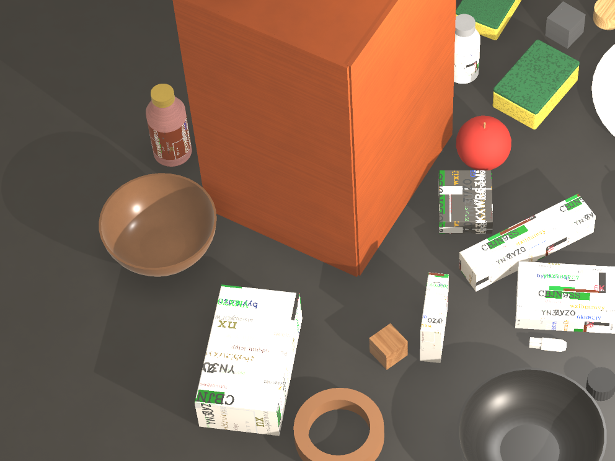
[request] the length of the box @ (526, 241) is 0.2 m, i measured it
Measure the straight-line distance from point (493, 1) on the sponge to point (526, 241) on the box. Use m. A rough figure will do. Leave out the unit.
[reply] 0.4
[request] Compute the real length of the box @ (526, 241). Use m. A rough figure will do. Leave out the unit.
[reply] 0.2
